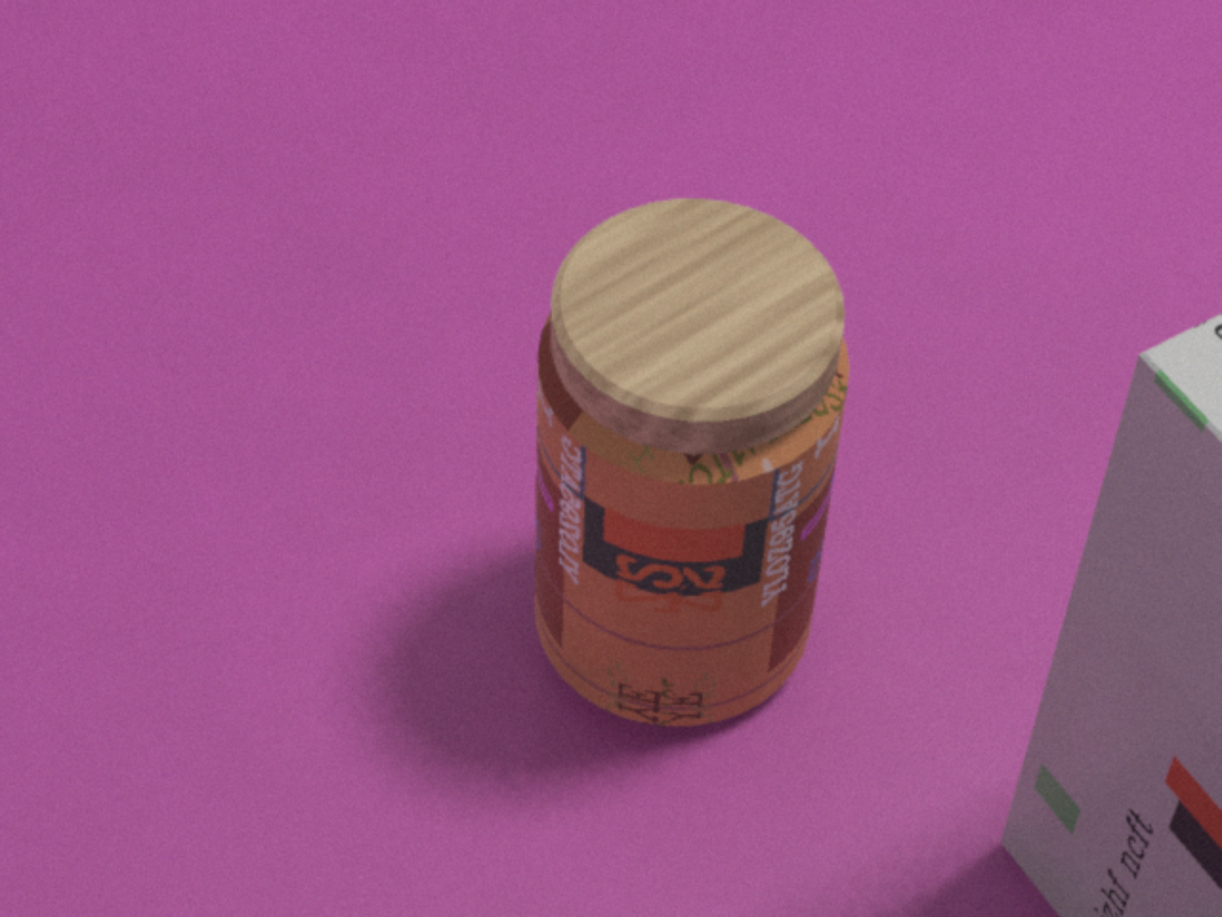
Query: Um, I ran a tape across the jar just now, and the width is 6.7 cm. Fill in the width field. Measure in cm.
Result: 6.7 cm.
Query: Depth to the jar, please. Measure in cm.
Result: 58.3 cm.
